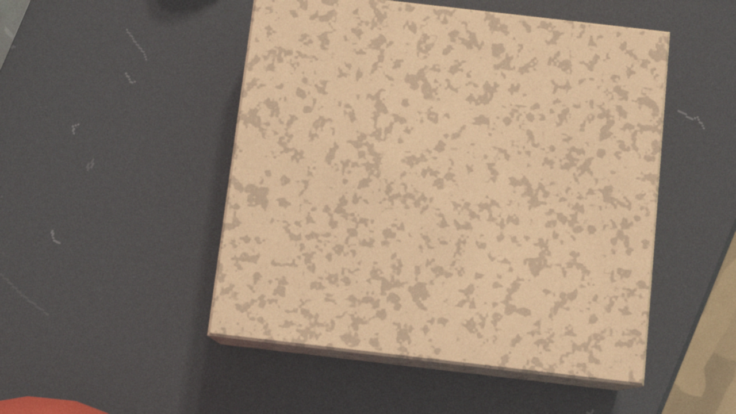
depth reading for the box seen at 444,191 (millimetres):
355
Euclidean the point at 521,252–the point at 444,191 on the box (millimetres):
28
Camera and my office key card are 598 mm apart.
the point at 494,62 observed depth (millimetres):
362
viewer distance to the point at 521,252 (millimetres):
351
